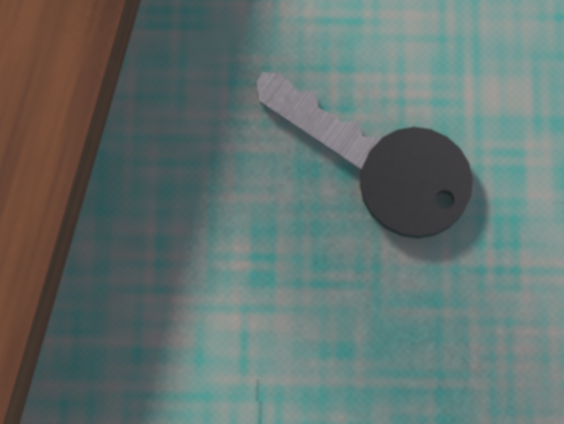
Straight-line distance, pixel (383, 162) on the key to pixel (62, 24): 7 cm.
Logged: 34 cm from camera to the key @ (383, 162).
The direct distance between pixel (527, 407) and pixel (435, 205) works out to 5 cm.
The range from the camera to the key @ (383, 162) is 34 cm.
